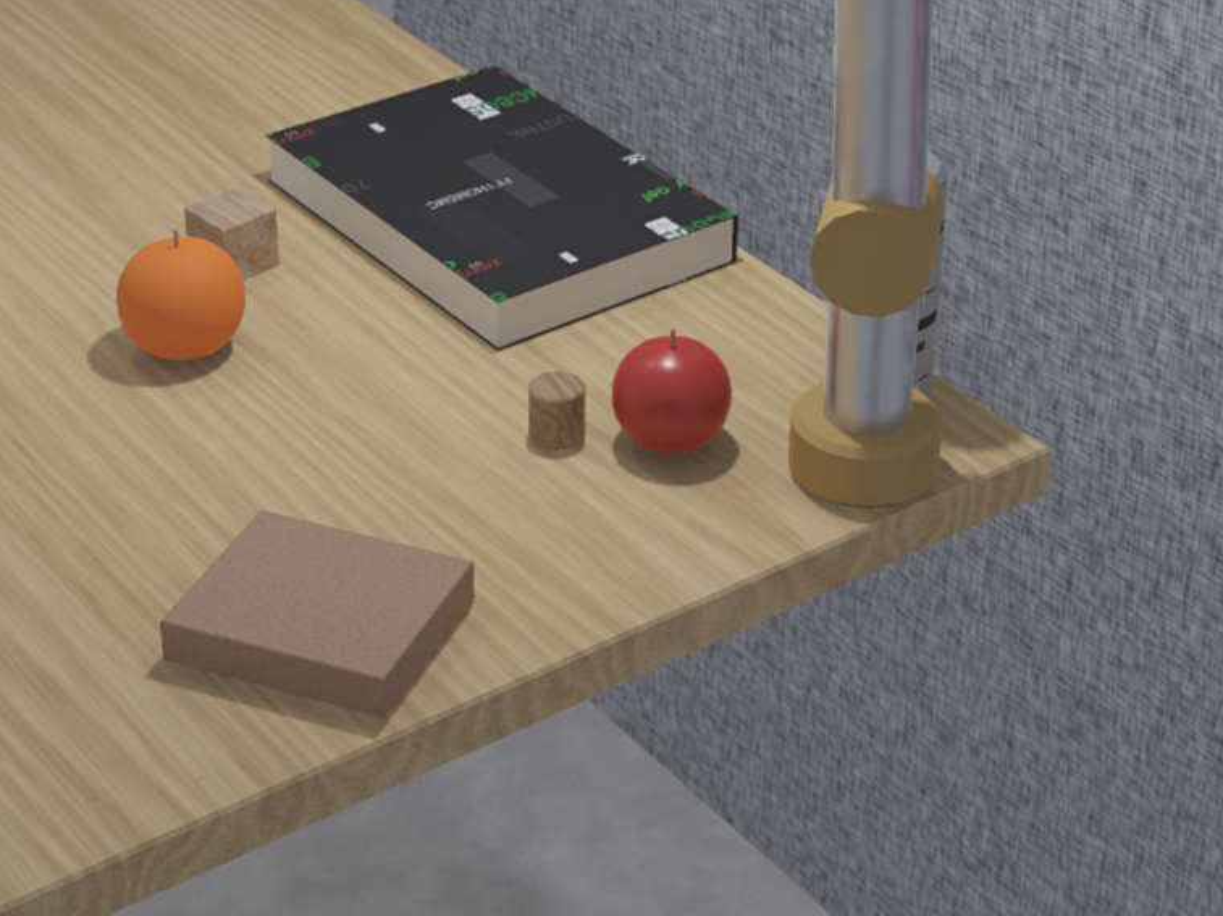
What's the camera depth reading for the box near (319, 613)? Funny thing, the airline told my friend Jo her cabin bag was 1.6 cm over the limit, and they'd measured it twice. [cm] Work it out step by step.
Actual span ≈ 11.6 cm
Edge pixels: (197, 581), (440, 642)
Apparent span = √((440 - 197)² + (642 - 581)²) = 251 px
Focal length ≈ 2750 px
Depth = focal length × actual span / apparent span = 2750 × 11.6 / 251 = 127.1 cm
